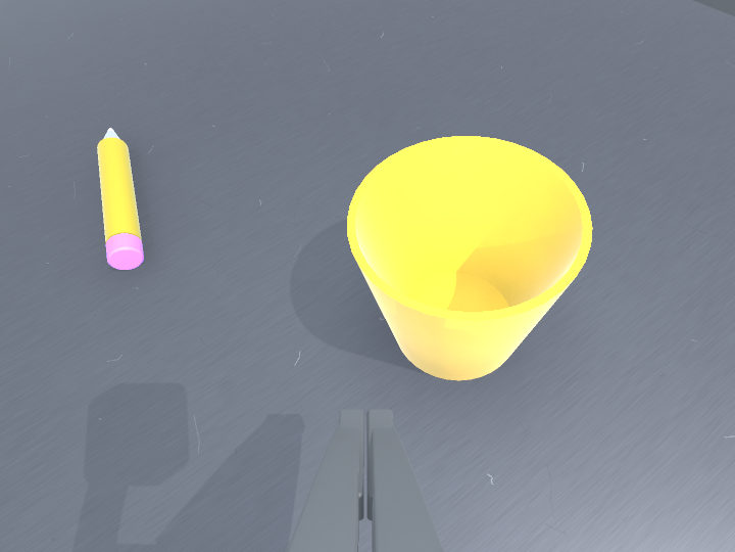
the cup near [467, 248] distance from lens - 23 centimeters
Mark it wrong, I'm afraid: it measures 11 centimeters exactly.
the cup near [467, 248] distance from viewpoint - 11 centimeters
